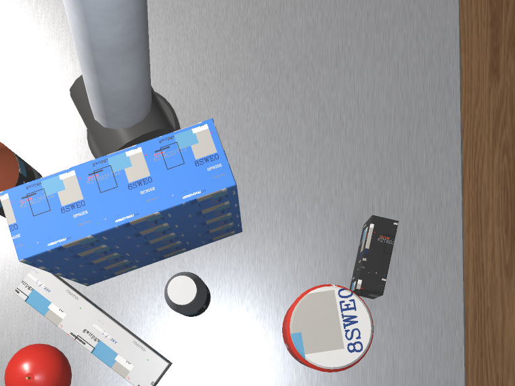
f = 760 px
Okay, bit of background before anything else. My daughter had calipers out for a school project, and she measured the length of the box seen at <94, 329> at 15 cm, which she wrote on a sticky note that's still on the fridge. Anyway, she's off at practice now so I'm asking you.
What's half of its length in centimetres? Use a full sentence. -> Going by the figure you gave, it's 7.5 cm.
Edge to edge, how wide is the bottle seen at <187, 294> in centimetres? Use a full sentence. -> The bottle seen at <187, 294> measures 3.3 cm across.
